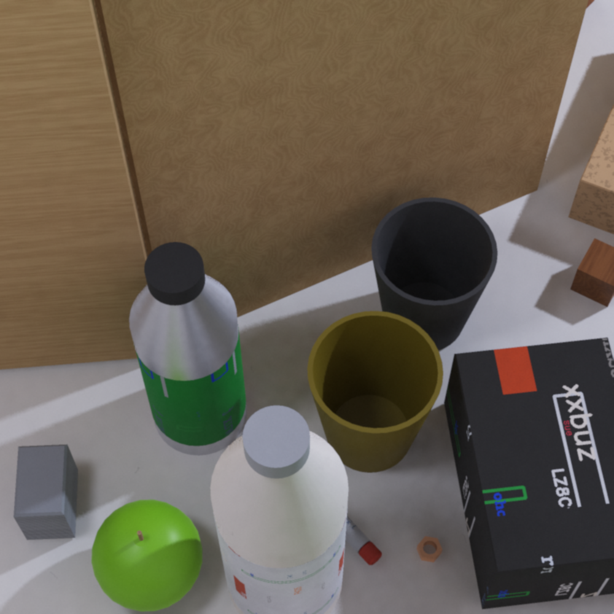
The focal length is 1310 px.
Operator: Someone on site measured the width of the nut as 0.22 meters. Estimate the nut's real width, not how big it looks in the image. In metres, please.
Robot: That 0.22 meters doesn't fit this picture. I'd estimate 0.015 meters.
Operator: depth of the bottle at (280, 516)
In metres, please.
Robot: The depth is 0.609 meters.
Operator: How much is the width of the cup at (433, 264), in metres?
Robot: That'd be about 0.073 meters.
